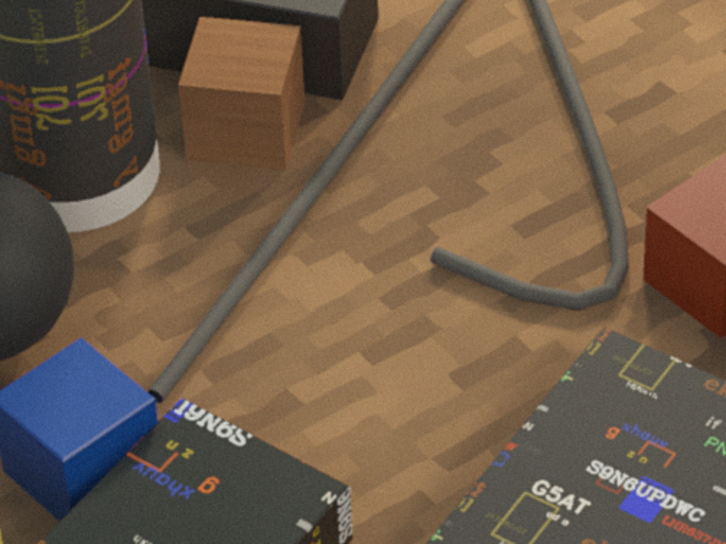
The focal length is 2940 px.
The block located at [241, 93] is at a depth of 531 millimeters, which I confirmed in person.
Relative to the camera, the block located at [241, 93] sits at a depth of 531 millimeters.
